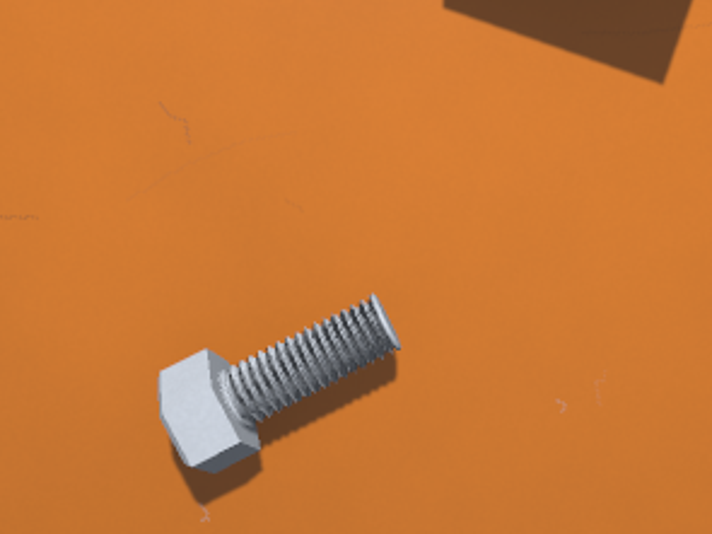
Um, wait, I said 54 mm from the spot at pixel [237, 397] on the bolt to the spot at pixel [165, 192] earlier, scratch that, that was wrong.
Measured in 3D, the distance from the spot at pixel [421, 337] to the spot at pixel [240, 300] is 30 mm.
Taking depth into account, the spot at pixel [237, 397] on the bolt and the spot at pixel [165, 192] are 35 mm apart.
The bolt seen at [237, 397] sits 137 mm from the camera.
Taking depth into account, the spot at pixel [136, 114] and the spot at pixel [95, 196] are 15 mm apart.
